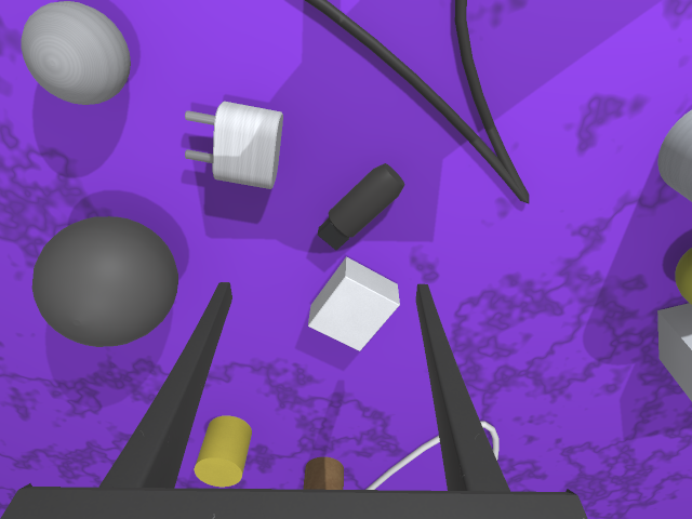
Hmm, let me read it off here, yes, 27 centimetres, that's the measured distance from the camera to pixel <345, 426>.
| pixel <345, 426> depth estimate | 27 centimetres |
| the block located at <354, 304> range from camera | 20.3 centimetres |
